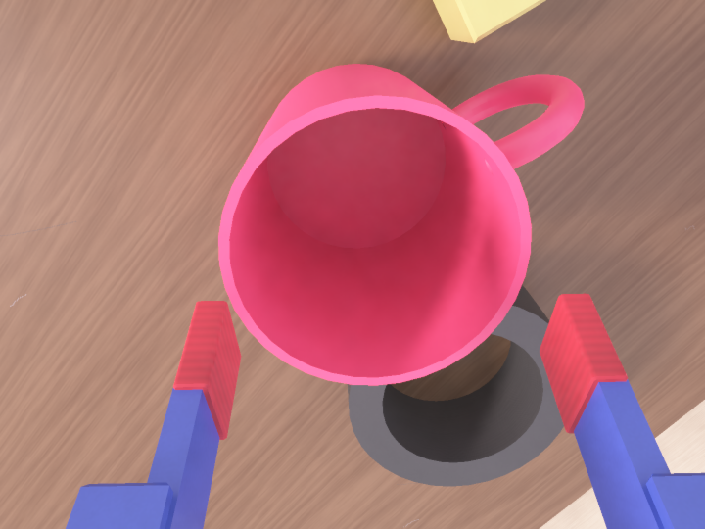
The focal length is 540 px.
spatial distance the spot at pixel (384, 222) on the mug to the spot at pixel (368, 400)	8 cm
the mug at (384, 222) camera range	26 cm
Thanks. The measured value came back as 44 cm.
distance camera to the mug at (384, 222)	44 cm
